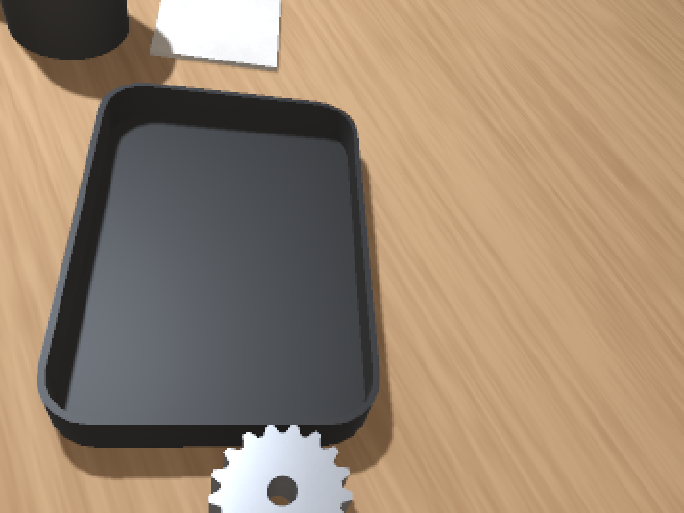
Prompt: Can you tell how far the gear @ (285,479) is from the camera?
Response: 10 in.

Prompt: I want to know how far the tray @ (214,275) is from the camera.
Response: 12.7 in.

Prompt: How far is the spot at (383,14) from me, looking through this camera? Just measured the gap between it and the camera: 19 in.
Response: 19 in.

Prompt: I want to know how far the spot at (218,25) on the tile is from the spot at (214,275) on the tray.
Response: 7.6 in.

